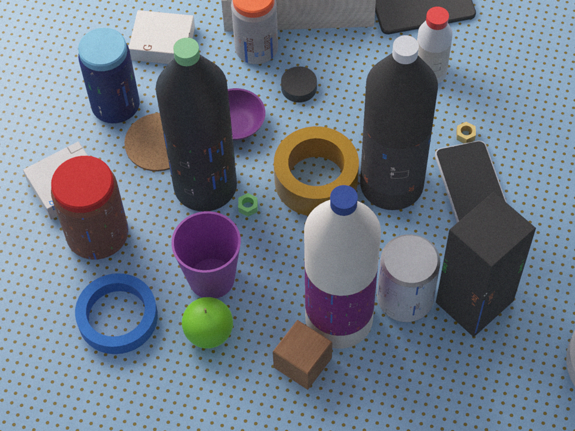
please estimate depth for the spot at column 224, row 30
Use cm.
approximately 193 centimetres

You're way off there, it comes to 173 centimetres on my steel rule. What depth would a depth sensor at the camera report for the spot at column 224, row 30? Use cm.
173 centimetres

